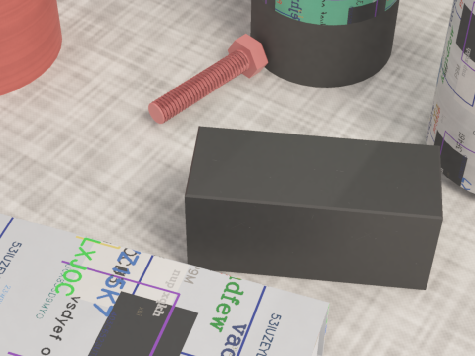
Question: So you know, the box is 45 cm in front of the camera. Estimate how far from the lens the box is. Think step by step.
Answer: Distance from the camera ≈ 45.0 cm, as given
There's nothing to calculate: the depth is 45.0 cm.
